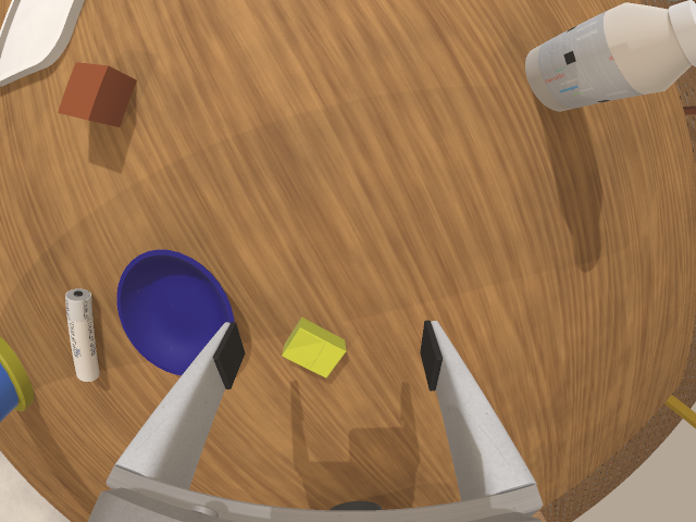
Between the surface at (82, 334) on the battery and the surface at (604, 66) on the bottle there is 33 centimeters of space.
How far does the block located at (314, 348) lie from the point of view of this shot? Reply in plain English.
The range from the camera to the block located at (314, 348) is 15.5 centimeters.
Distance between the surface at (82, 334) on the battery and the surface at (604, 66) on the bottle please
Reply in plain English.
The 3D distance between the surface at (82, 334) on the battery and the surface at (604, 66) on the bottle comes to 33 centimeters.
